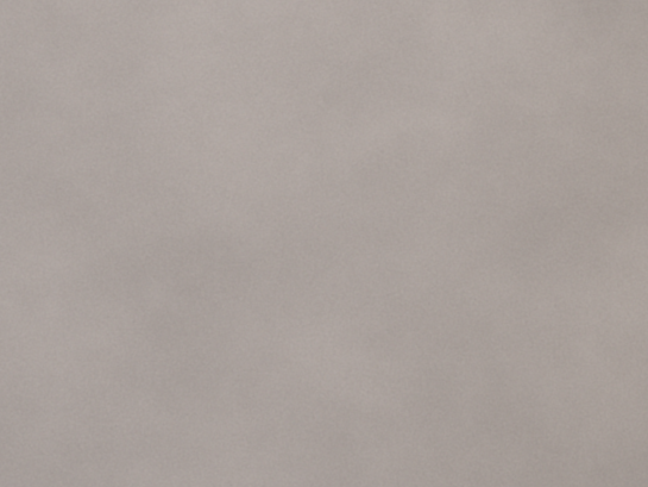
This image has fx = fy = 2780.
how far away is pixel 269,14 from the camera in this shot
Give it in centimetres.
roughly 98.8 cm
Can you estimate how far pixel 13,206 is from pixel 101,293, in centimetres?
roughly 4.6 cm
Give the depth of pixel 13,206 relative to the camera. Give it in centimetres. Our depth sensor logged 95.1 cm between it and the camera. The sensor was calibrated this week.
95.1 cm
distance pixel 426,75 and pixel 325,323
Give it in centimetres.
roughly 10.3 cm
